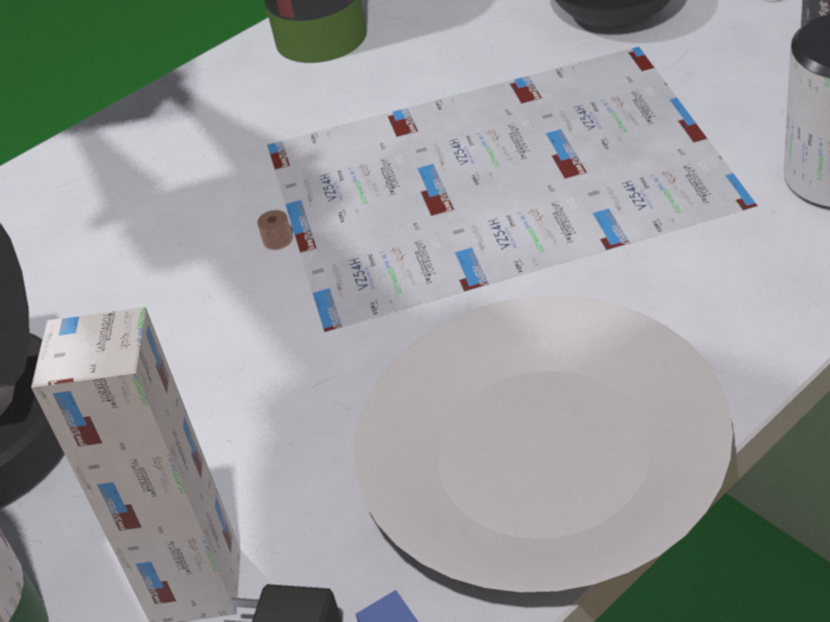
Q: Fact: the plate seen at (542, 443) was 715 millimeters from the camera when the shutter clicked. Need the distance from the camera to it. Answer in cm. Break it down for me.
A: Distance: about 71.5 cm (given)
No estimate is needed, so the answer is 71.5 cm.
